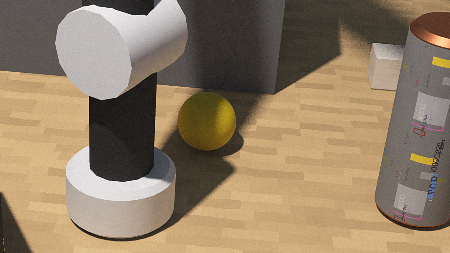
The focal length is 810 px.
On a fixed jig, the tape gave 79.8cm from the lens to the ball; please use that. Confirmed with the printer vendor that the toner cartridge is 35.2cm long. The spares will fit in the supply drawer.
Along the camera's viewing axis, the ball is 79.8cm out.
